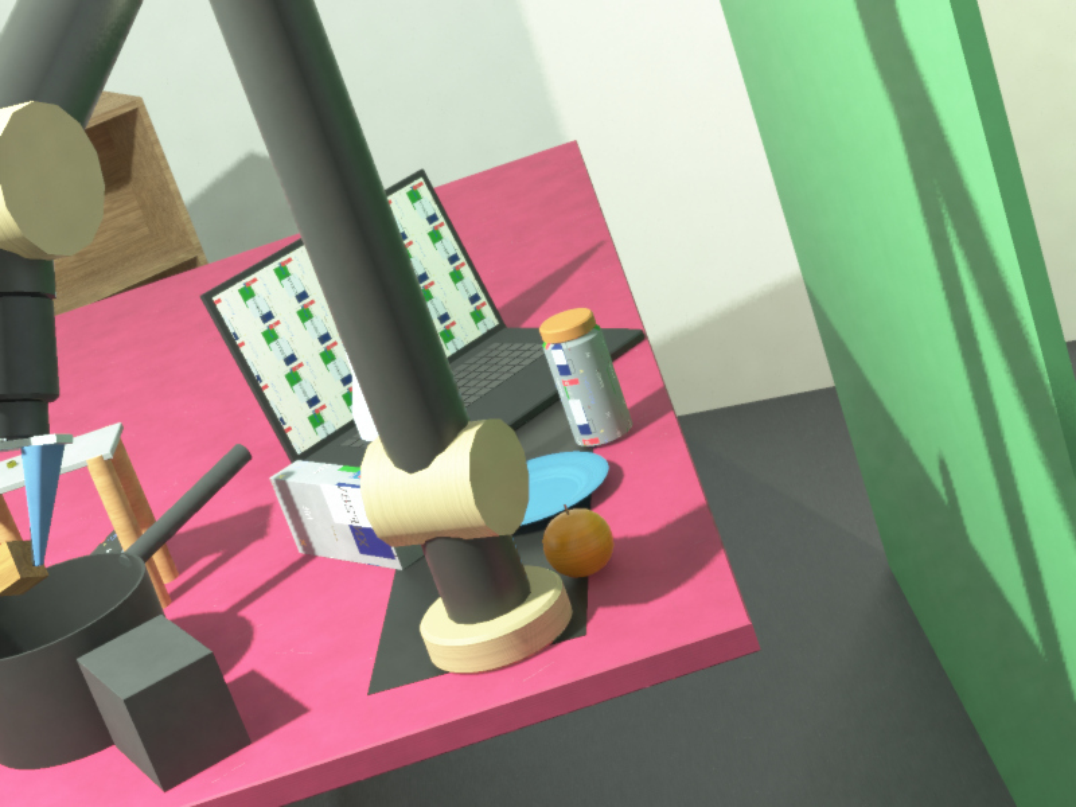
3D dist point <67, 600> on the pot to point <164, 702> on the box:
0.32 m
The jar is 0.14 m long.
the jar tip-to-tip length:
0.14 m
